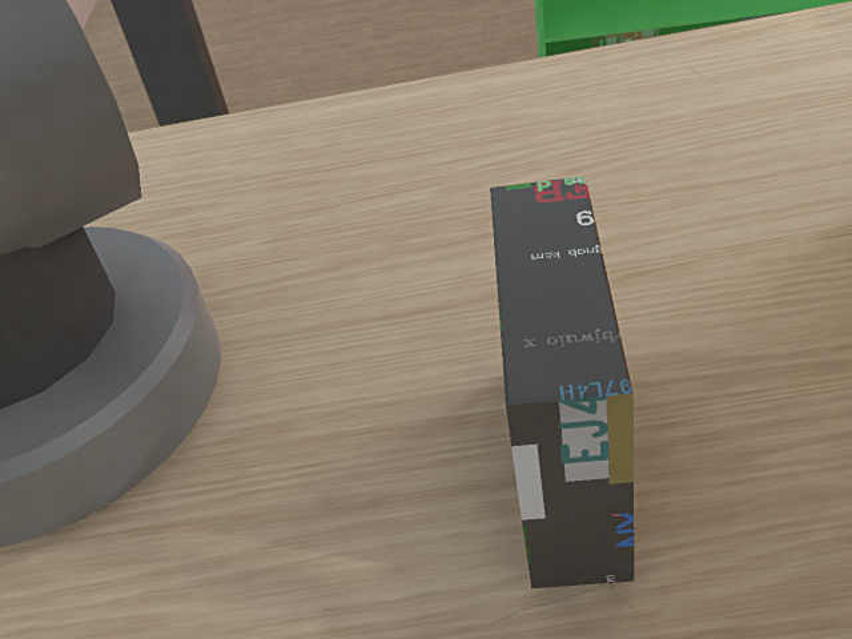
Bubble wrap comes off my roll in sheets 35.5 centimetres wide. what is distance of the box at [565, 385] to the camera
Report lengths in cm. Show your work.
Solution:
Physical size ≈ 2.7 cm
Edge pixels: (505, 388), (628, 376)
Apparent size = √((628 - 505)² + (388 - 376)²) = 124 px
Focal length ≈ 910 px
Depth = focal length × physical size / apparent size = 910 × 2.7 / 124 = 19.8 cm
